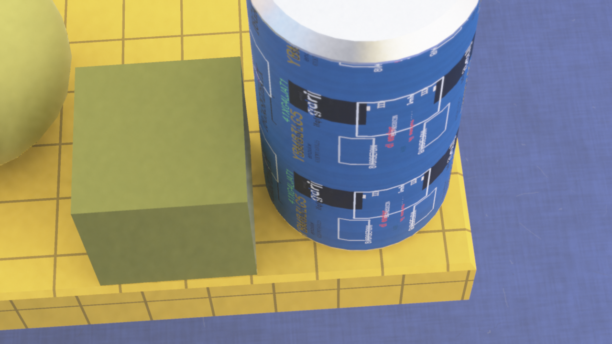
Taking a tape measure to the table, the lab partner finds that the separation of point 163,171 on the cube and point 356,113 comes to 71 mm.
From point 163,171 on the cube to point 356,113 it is 71 mm.
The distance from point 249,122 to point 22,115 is 86 mm.
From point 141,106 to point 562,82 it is 896 mm.
